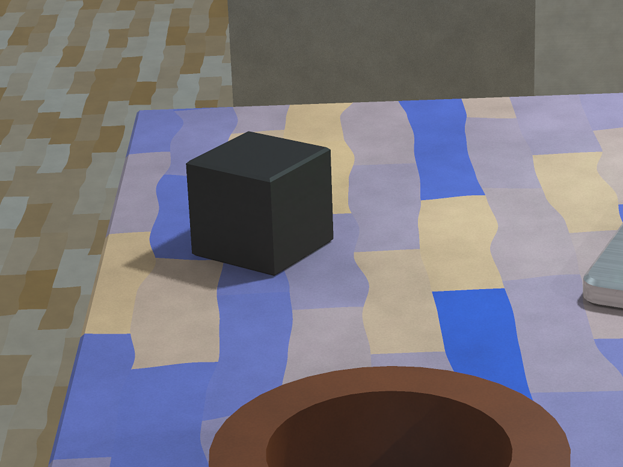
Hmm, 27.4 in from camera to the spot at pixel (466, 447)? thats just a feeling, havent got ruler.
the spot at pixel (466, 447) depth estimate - 22.7 in
